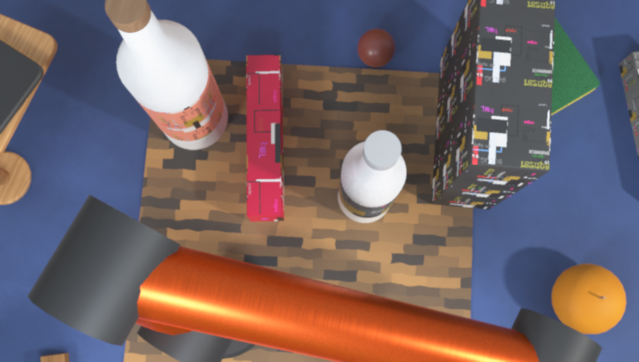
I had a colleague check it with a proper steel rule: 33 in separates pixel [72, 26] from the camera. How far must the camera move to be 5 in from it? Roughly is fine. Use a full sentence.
It works out to 28 in.
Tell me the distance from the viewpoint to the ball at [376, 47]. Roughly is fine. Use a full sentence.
Along the camera's viewing axis, the ball at [376, 47] is 31 in out.
